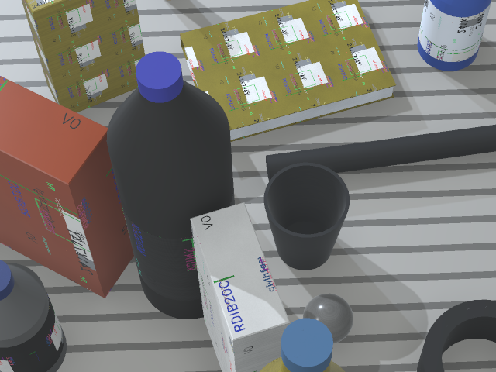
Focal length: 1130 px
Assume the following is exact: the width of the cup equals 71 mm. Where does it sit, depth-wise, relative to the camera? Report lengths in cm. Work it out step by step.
Physical span ≈ 7.1 cm (your figure)
Edges: (264, 199), (339, 229)
Span in pixels = √((339 − 264)² + (229 − 199)²) = 81 px
Depth = focal length × physical span ÷ span in pixels = 1130 × 7.1 ÷ 81 = 99.0 cm
